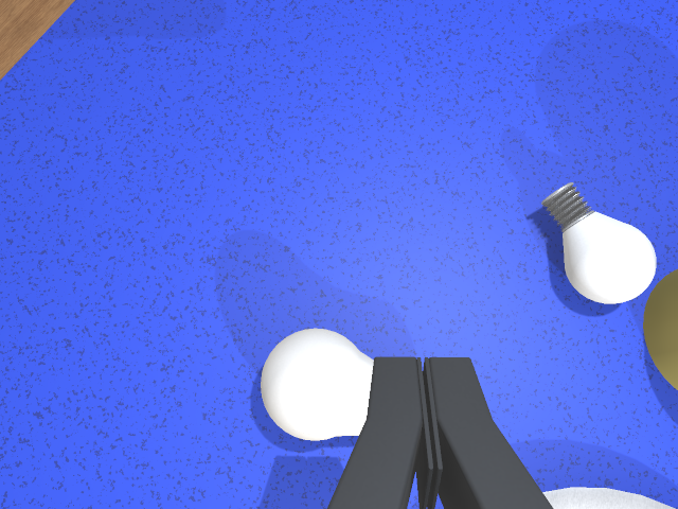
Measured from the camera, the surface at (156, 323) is 25.5 cm away.
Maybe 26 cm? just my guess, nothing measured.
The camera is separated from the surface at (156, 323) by 25.5 cm.
